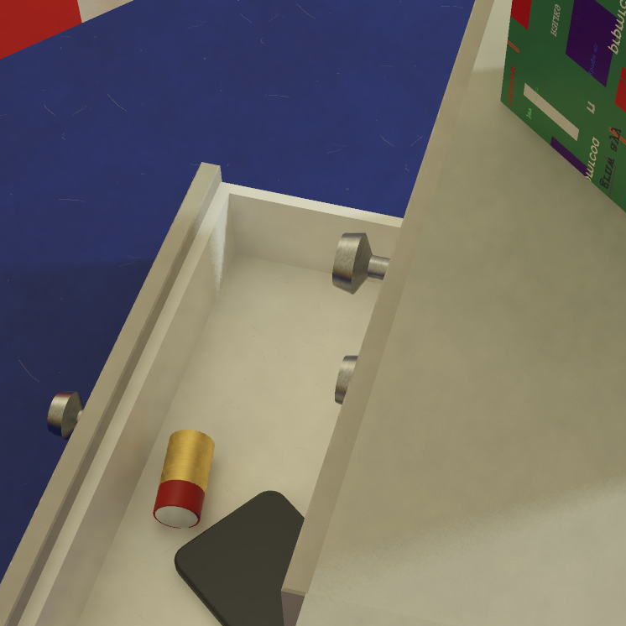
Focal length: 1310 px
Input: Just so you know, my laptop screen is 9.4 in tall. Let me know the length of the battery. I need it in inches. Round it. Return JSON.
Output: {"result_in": 2}
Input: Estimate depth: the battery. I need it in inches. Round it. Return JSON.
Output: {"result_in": 28}
